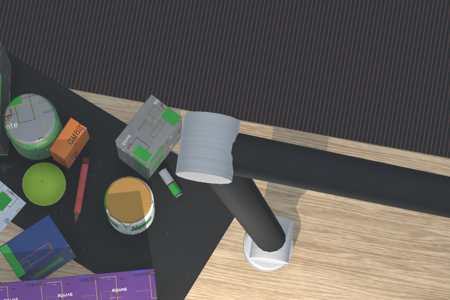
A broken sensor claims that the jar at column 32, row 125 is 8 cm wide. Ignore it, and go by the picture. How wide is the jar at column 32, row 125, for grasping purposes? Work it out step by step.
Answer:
Depth ~ 229.6 cm
Opposite edges: (9, 138), (57, 114)
Apparent span = sqrt((57 - 9)**2 + (138 - 114)**2) = 54 px
Focal length ~ 1470 px
True span = depth * apparent span / focal length = 229.6 * 54 / 1470 = 8.4 cm
